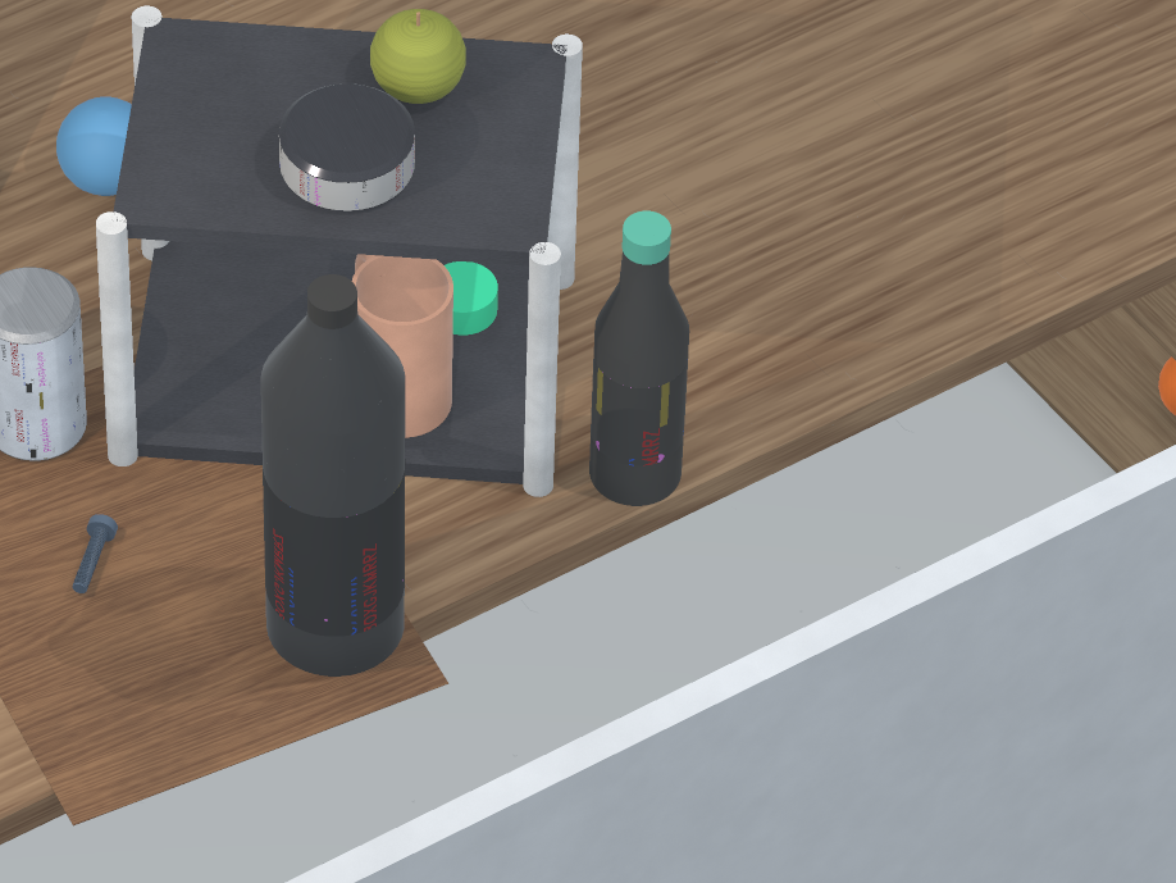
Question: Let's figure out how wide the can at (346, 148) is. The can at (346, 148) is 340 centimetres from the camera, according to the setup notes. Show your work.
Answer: Distance from the camera = 340.0 cm (from the question)
Endpoints: (279, 147), (414, 147)
Span in the image = 414 - 279 = 135 px
Focal length ≈ 6040 px
Actual span = distance from the camera · span in the image / focal length = 340.0 · 135 / 6040 = 7.6 cm
